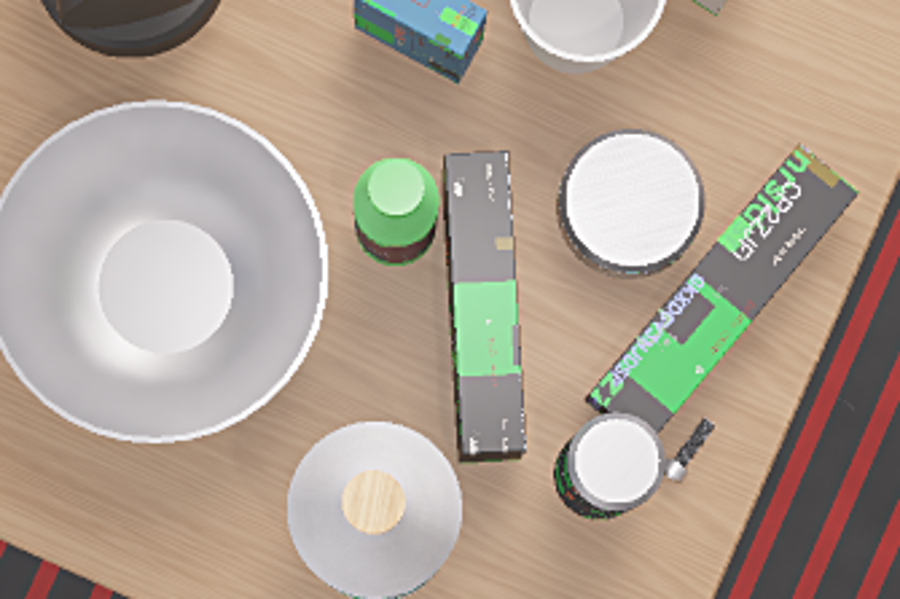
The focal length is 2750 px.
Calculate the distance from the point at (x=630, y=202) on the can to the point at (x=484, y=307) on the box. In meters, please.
0.12 m
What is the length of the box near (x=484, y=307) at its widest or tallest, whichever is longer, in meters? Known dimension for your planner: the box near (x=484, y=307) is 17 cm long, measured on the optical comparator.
0.17 m
